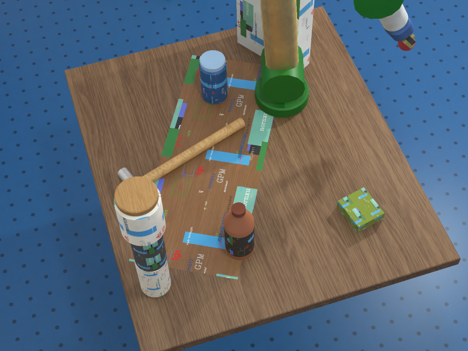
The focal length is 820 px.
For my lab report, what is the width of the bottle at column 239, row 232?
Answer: 0.2 feet
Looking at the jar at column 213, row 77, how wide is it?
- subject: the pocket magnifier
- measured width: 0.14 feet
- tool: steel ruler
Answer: 0.2 feet
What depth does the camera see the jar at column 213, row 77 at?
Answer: 6.5 feet
